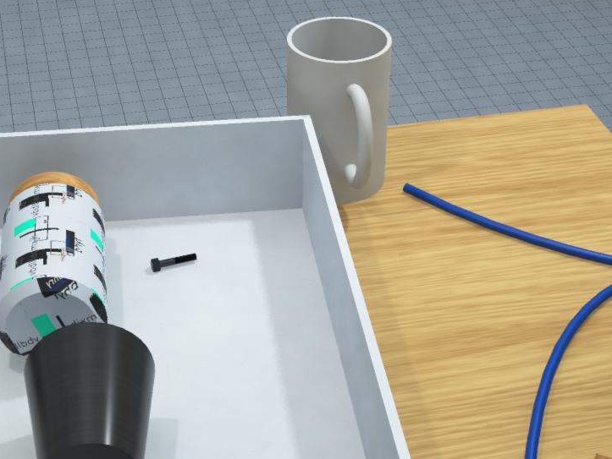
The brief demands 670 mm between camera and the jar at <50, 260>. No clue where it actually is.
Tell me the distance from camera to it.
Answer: Depth: 774 mm.
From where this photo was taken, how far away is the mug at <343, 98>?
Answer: 904 mm or so.
